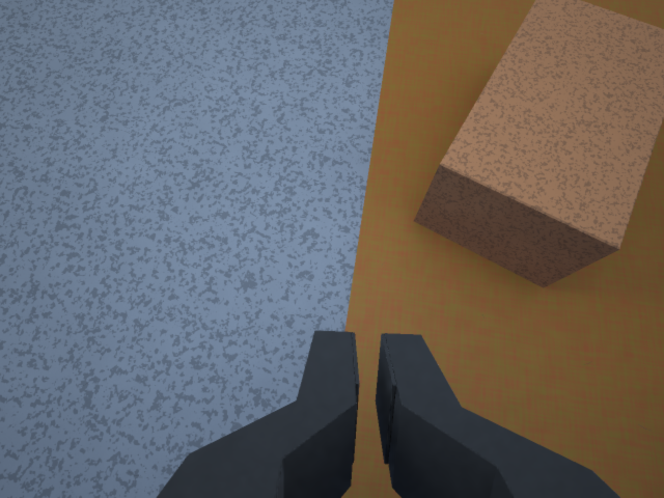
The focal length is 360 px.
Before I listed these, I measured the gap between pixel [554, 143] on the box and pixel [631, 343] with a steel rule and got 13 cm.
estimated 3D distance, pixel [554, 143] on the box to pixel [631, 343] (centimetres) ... 13
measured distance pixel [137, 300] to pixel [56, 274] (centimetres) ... 6
